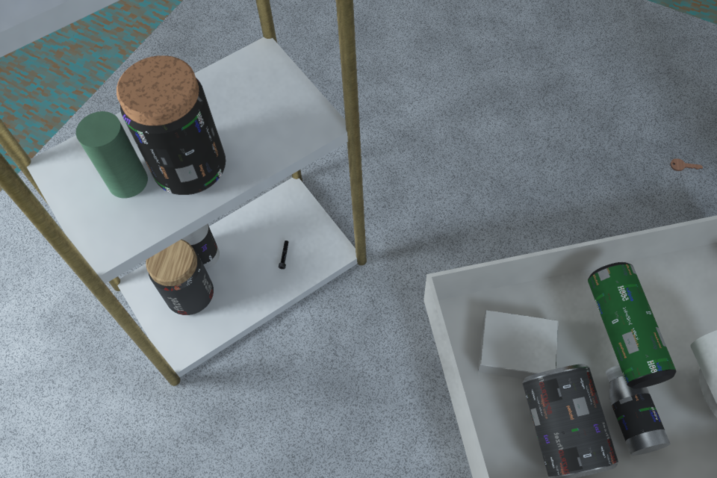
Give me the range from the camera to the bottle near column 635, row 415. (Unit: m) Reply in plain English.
About 0.79 meters from the camera.
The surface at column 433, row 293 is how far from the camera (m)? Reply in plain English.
Approximately 0.83 meters.
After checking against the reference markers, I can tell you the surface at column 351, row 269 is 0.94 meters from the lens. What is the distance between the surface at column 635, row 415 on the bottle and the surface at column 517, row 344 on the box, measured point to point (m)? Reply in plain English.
I get 0.15 meters.
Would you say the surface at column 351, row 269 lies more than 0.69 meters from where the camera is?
Yes
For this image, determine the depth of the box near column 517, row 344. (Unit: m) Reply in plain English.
0.85 meters from the camera.
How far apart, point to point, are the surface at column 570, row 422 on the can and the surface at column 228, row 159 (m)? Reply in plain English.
It comes to 0.44 meters.
